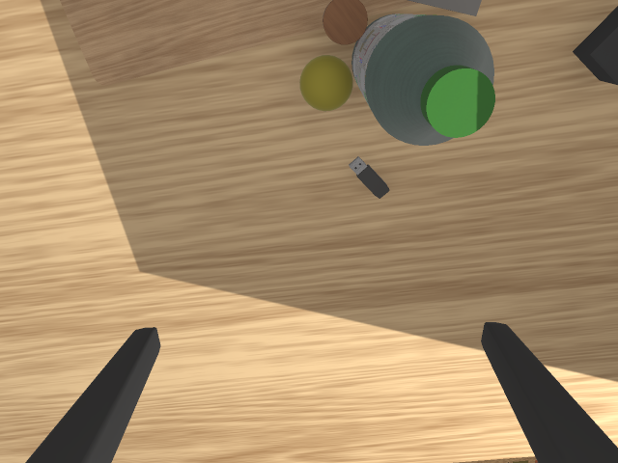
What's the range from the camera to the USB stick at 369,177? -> 0.403 meters.
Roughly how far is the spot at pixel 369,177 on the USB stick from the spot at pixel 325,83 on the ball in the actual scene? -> 0.103 meters.
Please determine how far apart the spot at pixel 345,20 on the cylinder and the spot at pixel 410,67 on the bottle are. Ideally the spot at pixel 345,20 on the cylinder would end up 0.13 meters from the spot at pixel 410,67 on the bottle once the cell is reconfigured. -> 0.132 meters.
